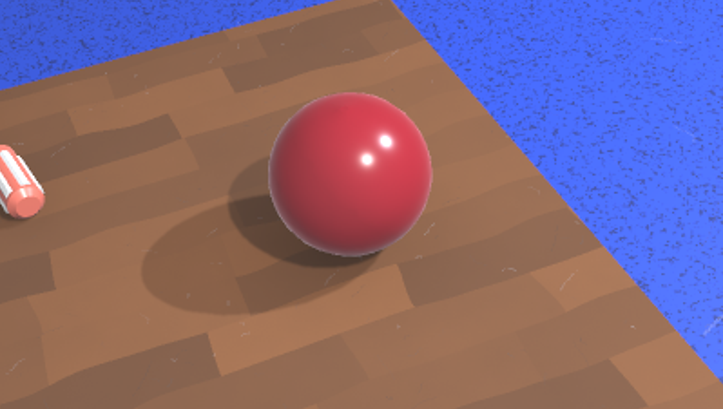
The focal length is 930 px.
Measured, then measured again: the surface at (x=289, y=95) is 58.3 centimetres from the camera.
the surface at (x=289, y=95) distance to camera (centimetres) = 58.3
